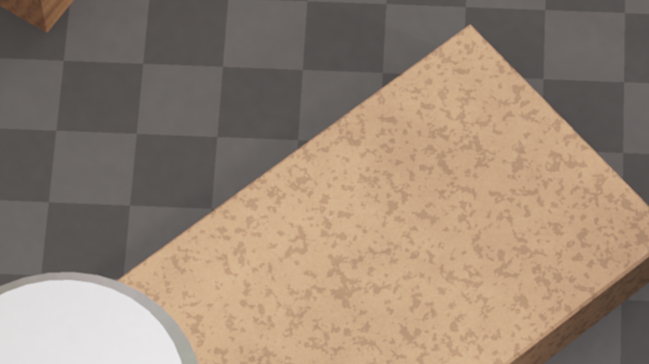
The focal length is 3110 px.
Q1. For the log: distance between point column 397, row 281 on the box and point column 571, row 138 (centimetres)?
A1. They're about 6.4 centimeters apart.

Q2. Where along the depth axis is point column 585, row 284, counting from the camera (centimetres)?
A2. The depth is 82.7 centimeters.

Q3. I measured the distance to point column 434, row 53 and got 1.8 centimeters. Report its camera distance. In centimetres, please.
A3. I think there's been a mix-up: it looks like 86.1 centimeters, not 1.8 centimeters.

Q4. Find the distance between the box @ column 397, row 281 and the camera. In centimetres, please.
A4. About 82.9 centimeters from the camera.

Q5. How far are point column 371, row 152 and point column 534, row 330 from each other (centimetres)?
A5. Straight line: 6.9 centimeters.

